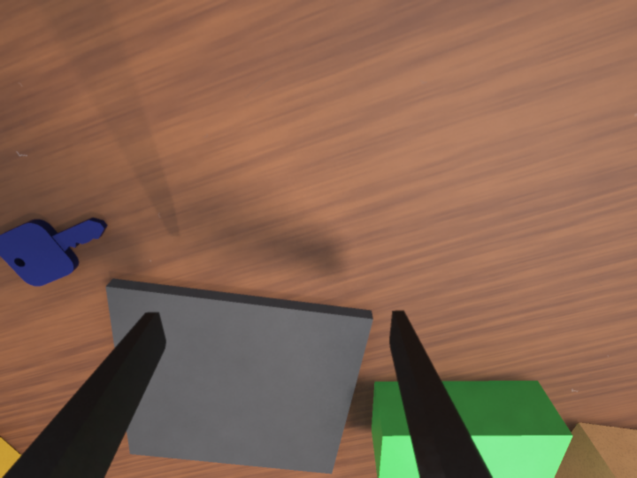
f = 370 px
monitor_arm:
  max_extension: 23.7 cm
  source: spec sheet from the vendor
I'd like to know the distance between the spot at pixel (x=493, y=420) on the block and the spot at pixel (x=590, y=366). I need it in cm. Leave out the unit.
5.5
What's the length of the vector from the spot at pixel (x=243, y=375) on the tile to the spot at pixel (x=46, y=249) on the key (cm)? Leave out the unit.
9.3
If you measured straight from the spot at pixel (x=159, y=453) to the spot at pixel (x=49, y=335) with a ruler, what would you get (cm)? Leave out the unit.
8.3
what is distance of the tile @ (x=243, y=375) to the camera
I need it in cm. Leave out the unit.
16.6
